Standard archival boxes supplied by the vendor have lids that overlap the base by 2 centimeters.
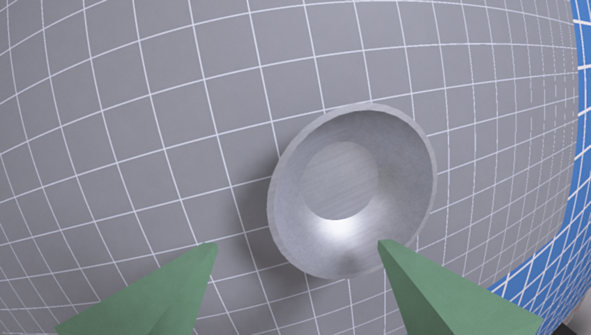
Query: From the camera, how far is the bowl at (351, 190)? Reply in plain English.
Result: The camera is 15 centimeters from the bowl at (351, 190).
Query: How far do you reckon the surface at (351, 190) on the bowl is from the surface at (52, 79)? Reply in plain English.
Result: Around 17 centimeters, point to point.
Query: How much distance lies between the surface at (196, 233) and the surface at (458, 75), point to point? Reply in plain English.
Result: It's about 18 centimeters.
